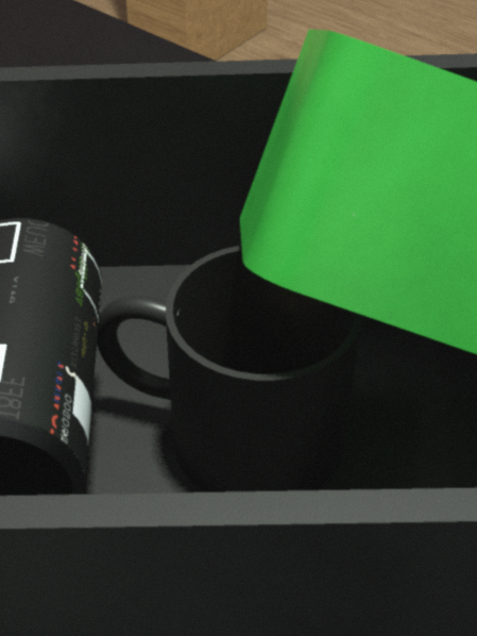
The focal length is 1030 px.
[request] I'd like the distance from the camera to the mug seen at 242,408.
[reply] 40.2 cm
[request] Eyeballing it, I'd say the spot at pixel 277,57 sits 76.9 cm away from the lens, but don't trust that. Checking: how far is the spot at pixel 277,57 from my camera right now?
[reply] 217.8 cm
